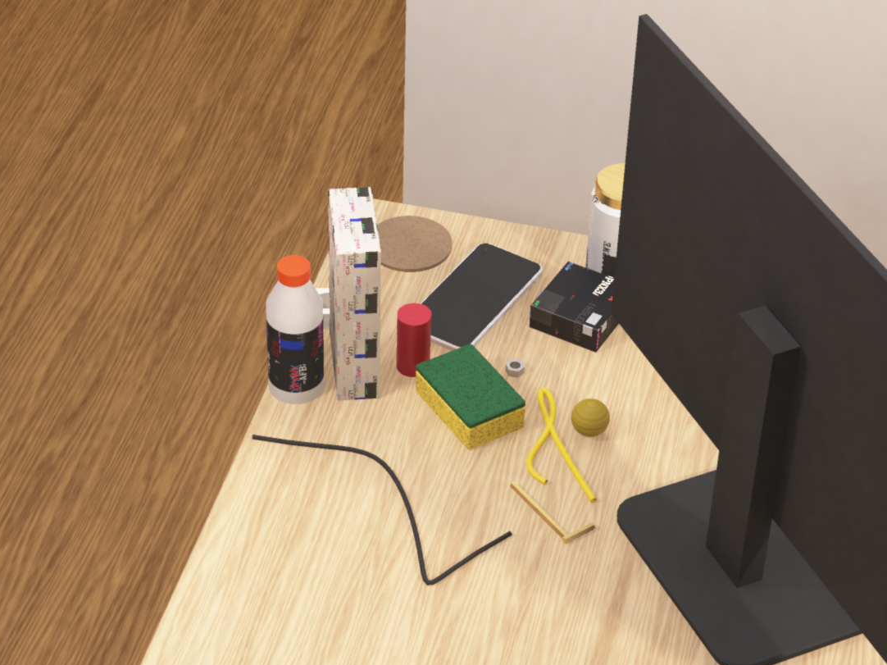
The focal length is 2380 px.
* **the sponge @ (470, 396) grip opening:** 0.07 m
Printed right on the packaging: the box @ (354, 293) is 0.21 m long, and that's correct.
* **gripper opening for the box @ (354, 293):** 0.05 m
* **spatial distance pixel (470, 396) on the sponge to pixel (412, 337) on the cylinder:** 0.09 m
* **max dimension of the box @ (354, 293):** 0.21 m
